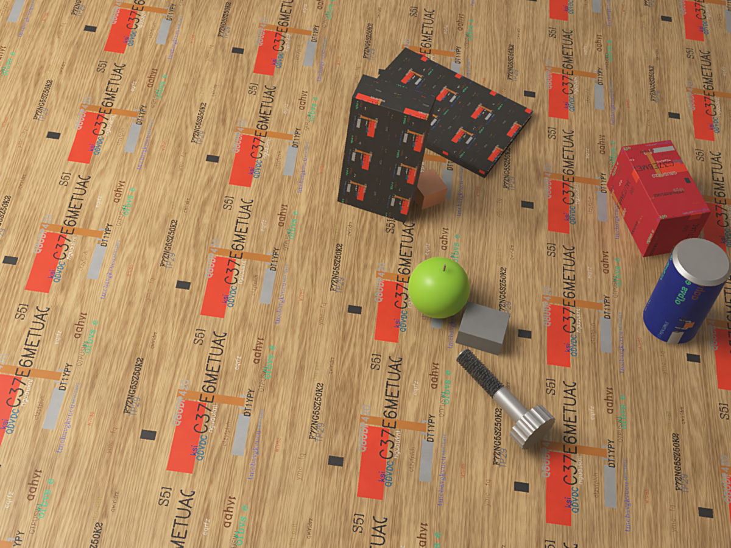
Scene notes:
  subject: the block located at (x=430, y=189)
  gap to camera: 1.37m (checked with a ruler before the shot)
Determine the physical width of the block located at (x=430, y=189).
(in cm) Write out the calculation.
Depth = 137.0 cm (given)
Edge pixels: (415, 193), (443, 182)
Span in pixels = sqrt((443 - 415)^2 + (193 - 182)^2) = 30 px
Focal length: about 1240 px
Physical span = depth * span in pixels / focal length = 137.0 * 30 / 1240 = 3.3 cm
